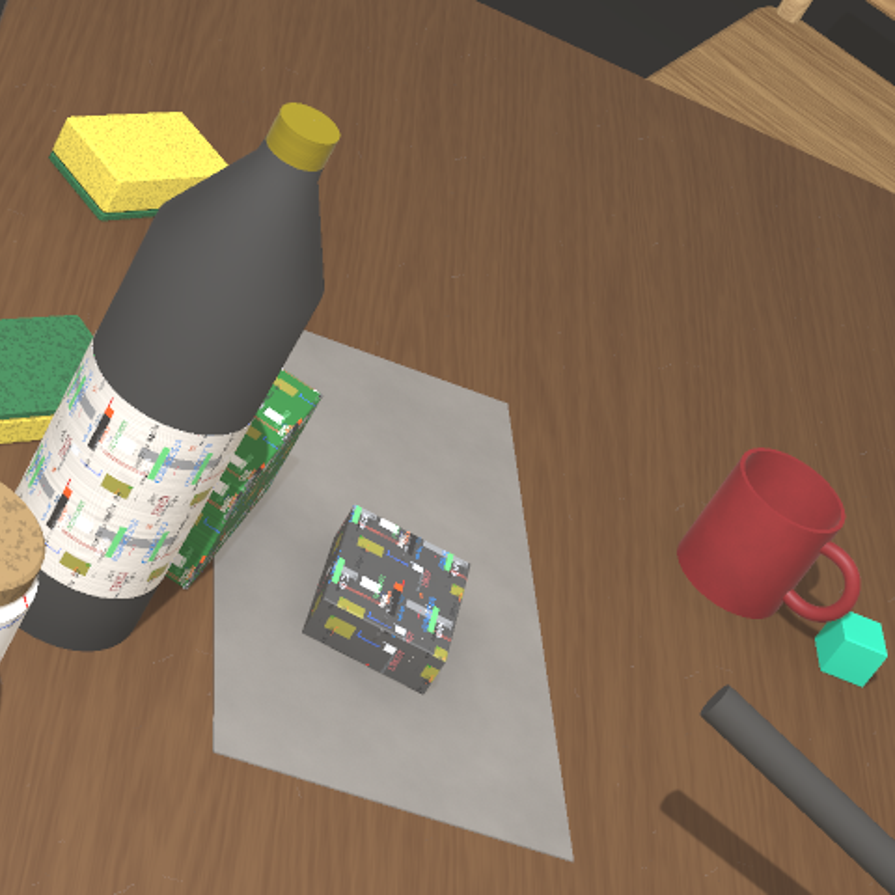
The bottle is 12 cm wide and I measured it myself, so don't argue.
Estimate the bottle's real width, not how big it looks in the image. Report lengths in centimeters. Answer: 12
